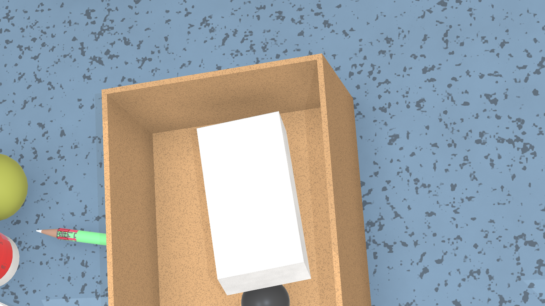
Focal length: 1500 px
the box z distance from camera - 1.29m
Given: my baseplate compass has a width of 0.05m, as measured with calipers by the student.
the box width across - 0.08m
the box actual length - 0.15m
